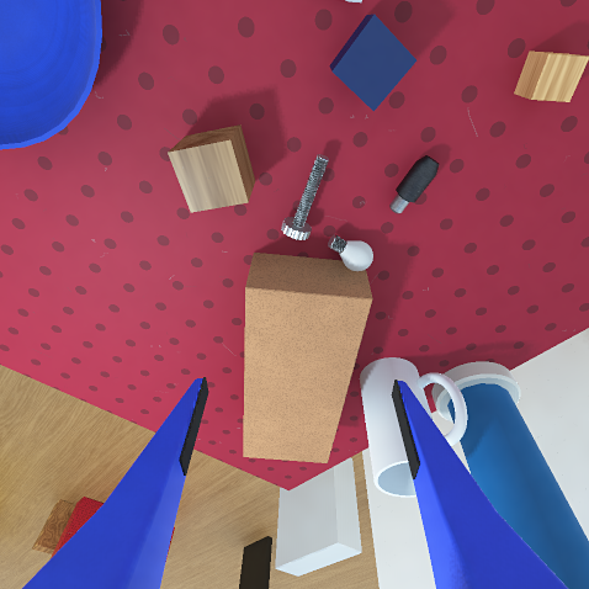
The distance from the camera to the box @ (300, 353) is 32cm.
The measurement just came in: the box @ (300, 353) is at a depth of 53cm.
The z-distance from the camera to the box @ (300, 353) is 53cm.
